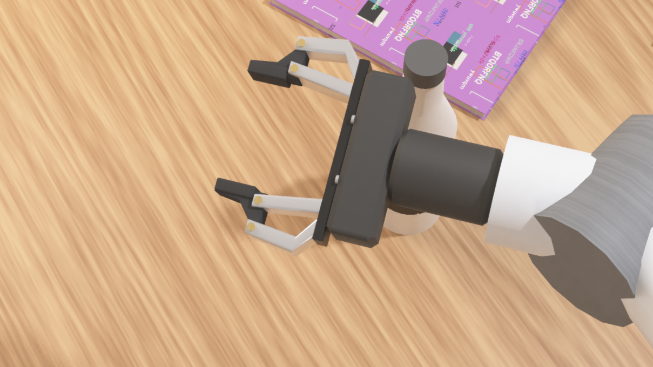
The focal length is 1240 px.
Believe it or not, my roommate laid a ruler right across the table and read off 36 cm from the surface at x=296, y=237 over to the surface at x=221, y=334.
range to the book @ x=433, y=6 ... 113.2 cm
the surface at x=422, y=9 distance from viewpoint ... 113.1 cm
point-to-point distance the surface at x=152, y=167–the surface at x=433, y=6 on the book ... 29.6 cm
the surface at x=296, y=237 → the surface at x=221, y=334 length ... 36 cm
